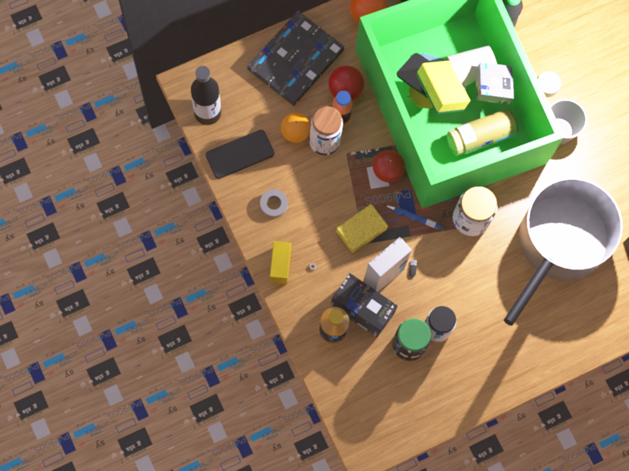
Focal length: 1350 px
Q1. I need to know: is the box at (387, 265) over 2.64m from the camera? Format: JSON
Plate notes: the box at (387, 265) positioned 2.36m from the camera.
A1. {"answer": false}

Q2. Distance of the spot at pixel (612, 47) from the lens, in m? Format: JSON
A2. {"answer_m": 2.64}

